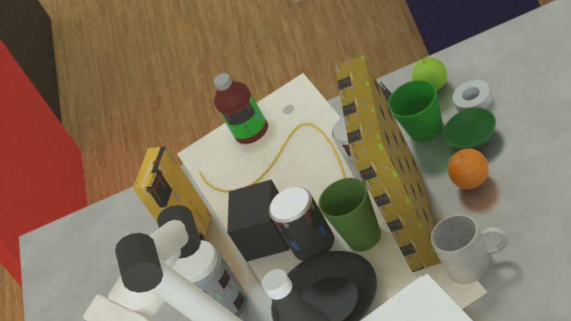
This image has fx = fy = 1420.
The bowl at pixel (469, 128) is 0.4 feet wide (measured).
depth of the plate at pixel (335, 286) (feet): 10.1
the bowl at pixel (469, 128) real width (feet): 0.4
